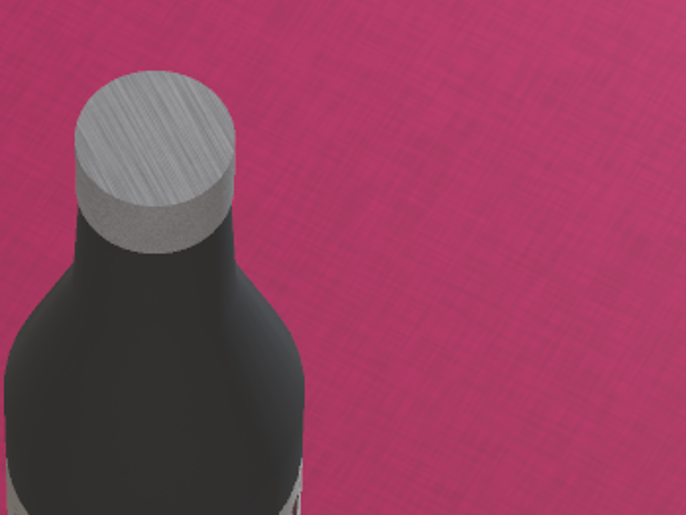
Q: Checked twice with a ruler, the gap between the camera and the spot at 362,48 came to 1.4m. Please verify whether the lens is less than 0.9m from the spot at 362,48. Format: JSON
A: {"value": false}
